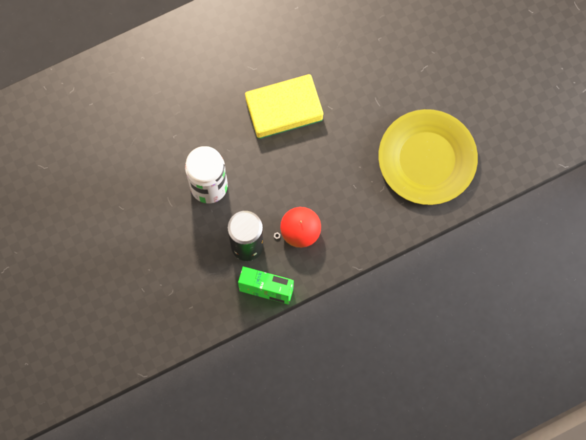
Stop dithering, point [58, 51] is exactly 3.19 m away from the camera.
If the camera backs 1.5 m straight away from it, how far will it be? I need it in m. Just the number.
4.69
